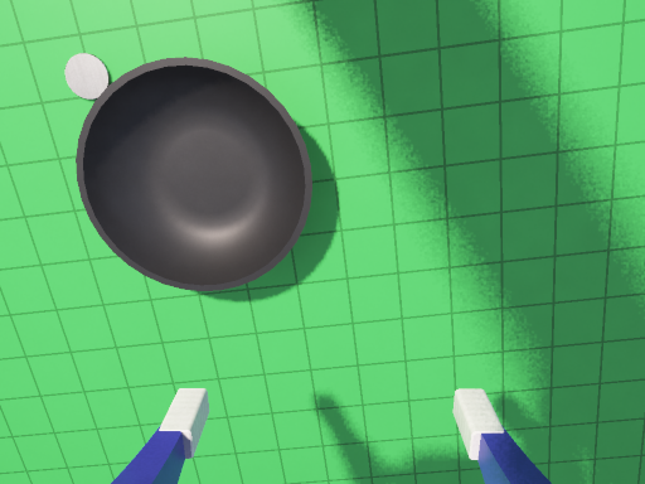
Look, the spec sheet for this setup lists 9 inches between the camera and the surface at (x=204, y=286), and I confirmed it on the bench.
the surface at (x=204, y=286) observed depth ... 9 inches
